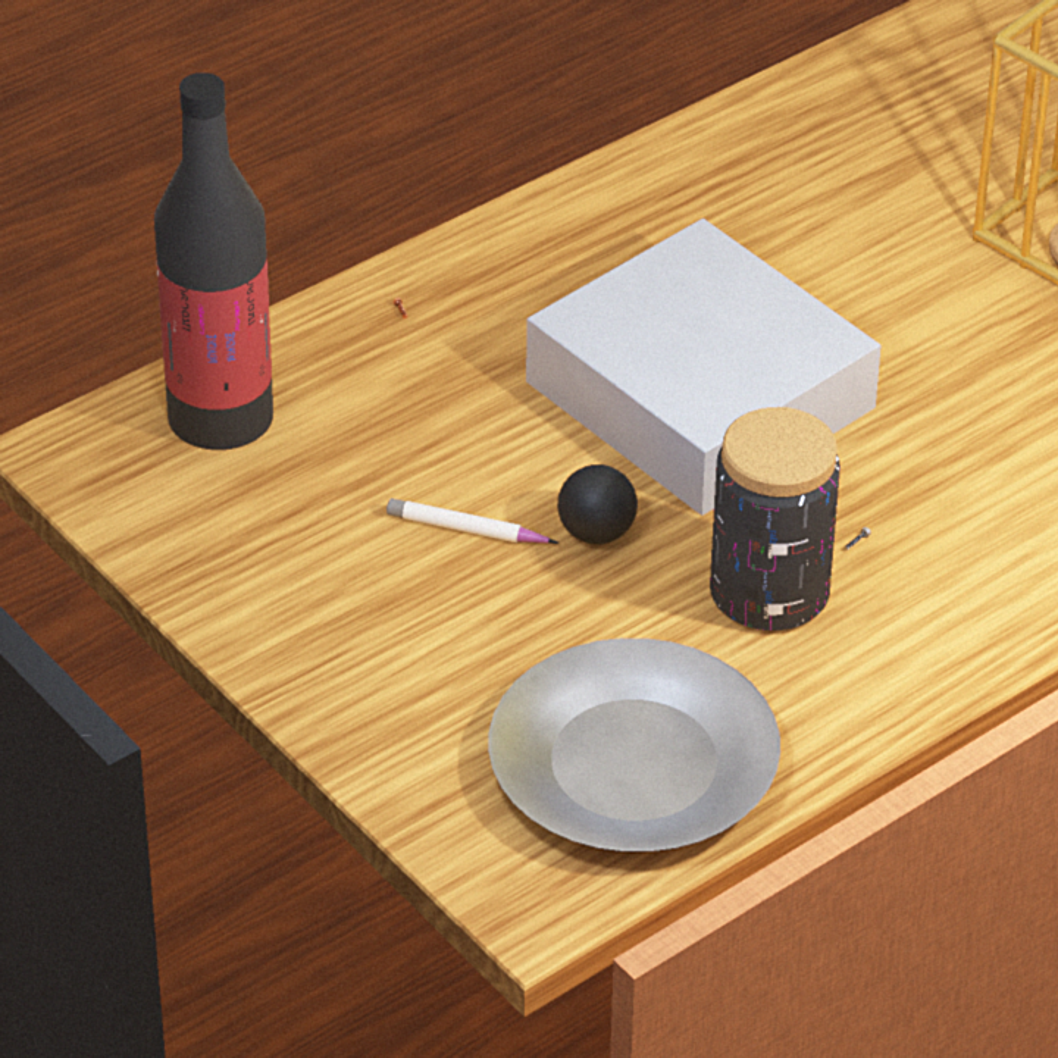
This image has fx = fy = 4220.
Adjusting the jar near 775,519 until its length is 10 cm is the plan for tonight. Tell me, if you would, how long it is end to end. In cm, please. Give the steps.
Distance from the camera ≈ 290.4 cm
Edge pixels: (769, 630), (781, 407)
Size in pixels = sqrt((781 - 769)^2 + (630 - 407)^2) = 223 px
Actual size = distance from the camera * size in pixels / focal length = 290.4 * 223 / 4220 = 15.3 cm
